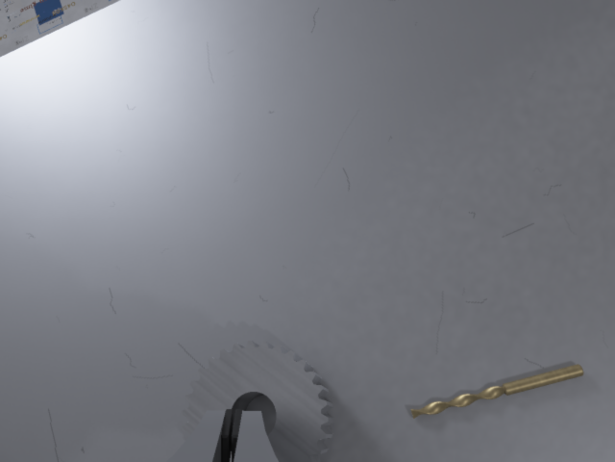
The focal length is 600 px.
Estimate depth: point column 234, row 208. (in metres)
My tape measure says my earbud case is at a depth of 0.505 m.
0.222 m.

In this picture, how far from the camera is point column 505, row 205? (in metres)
0.209 m.

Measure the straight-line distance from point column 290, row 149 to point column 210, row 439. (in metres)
0.12 m.

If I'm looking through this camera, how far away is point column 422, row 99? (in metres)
0.225 m.

